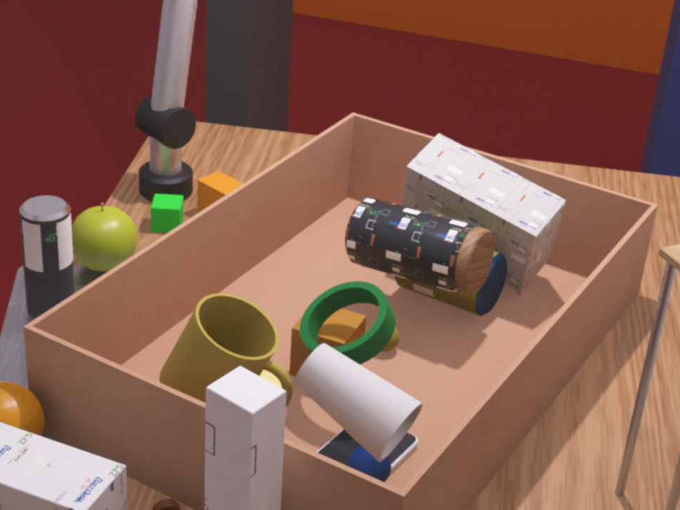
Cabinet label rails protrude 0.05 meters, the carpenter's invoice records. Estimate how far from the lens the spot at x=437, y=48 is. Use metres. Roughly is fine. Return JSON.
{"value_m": 4.33}

